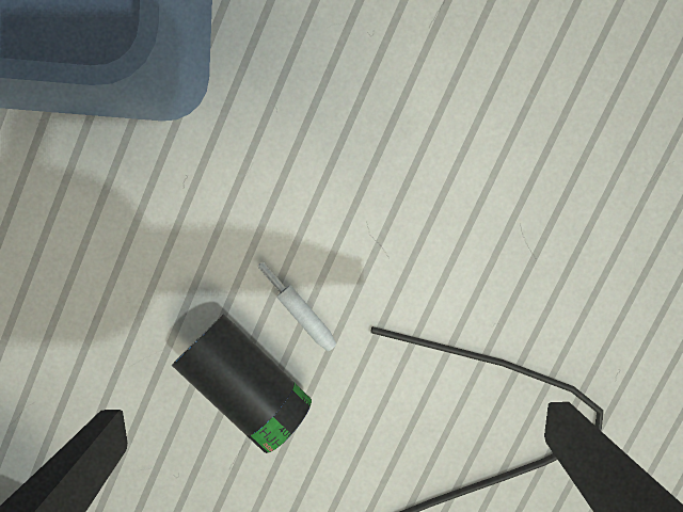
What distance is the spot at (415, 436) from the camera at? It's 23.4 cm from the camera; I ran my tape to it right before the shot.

The depth of the spot at (415, 436) is 23.4 cm.

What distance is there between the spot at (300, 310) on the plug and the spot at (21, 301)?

The distance from the spot at (300, 310) on the plug to the spot at (21, 301) is 14.1 cm.

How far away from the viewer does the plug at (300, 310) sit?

The plug at (300, 310) sits 21.4 cm from the camera.

